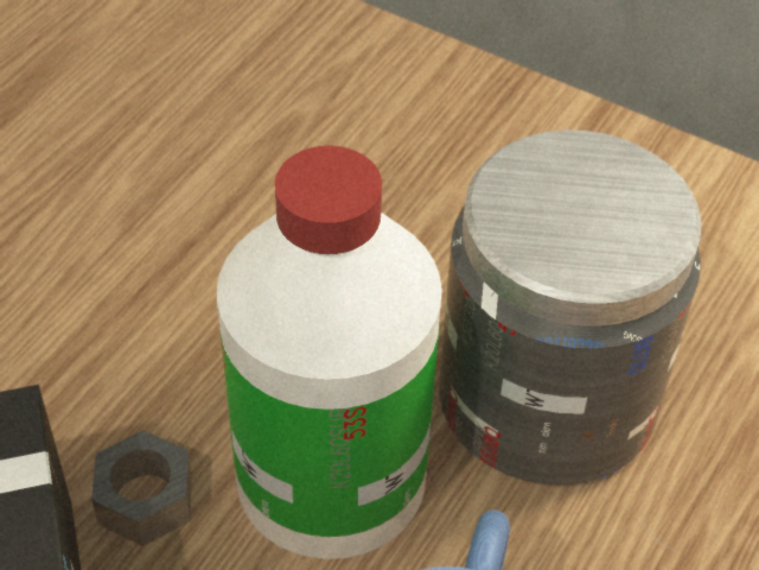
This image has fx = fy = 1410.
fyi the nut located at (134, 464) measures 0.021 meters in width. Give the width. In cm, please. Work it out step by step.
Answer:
True size ≈ 2.1 cm, as given
Answer: 2.1 cm
